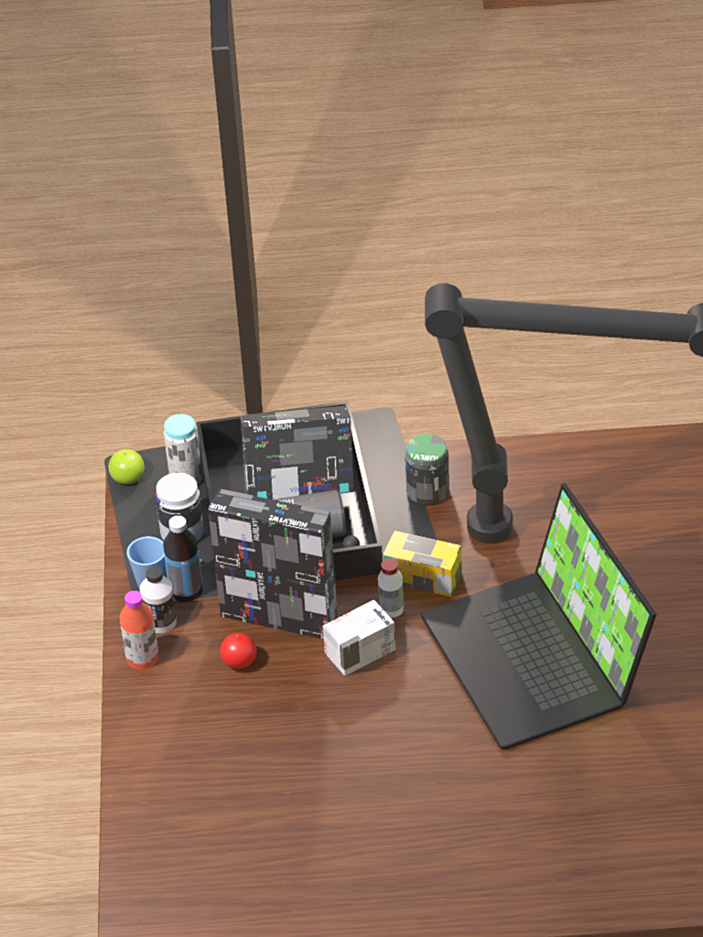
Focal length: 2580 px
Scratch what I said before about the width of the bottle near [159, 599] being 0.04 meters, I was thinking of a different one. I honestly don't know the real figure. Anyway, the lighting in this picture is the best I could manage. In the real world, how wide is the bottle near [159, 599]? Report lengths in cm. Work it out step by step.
Depth ~ 466.1 cm
Opposite edges: (144, 602), (173, 596)
Span in pixels = sqrt((173 - 144)**2 + (602 - 596)**2) = 30 px
Actual span = depth * span in pixels / focal length = 466.1 * 30 / 2580 = 5.4 cm
